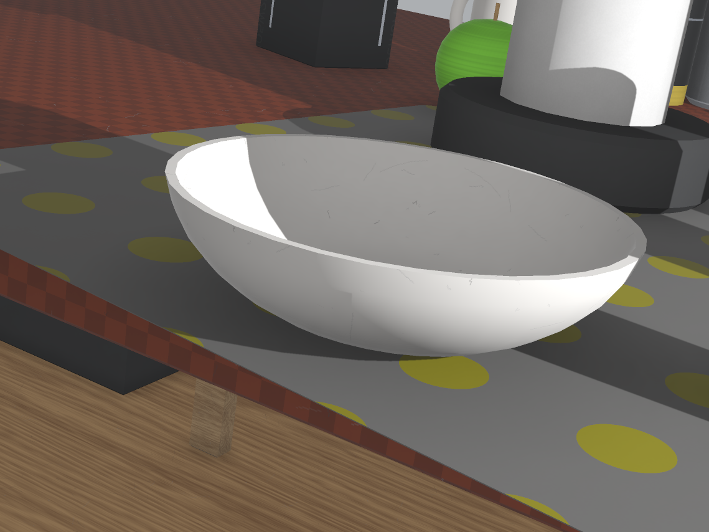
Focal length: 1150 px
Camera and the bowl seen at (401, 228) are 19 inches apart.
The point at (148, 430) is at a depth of 91.9 inches.
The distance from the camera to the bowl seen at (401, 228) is 19 inches.
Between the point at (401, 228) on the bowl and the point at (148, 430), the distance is 76.2 inches.
